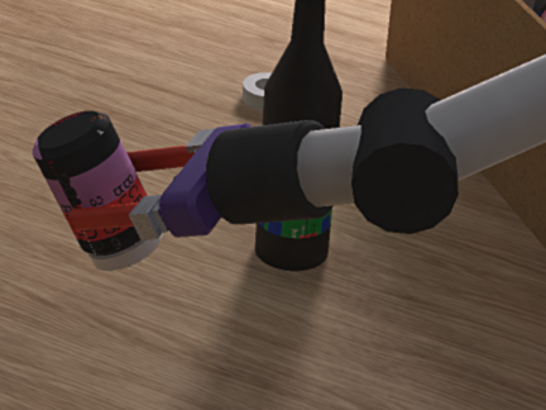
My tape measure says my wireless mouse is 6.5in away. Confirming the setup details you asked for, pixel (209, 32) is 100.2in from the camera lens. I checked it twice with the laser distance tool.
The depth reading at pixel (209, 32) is 100.2in.
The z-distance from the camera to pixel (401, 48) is 95.9in.
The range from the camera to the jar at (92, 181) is 57.8in.
